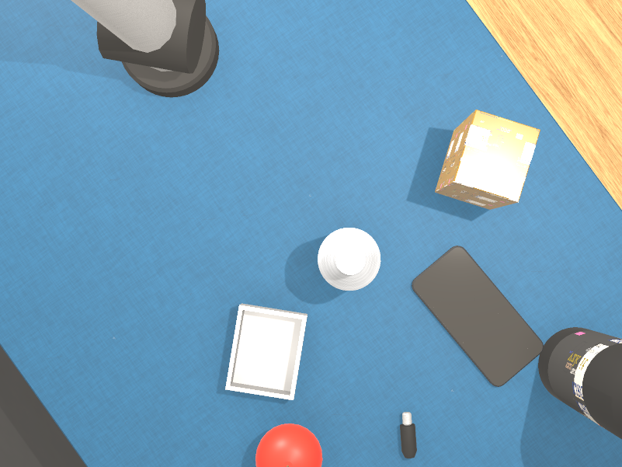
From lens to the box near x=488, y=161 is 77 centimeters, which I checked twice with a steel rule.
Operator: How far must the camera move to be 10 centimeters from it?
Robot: 67 centimeters.
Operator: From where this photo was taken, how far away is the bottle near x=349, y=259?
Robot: ~76.8 centimeters.
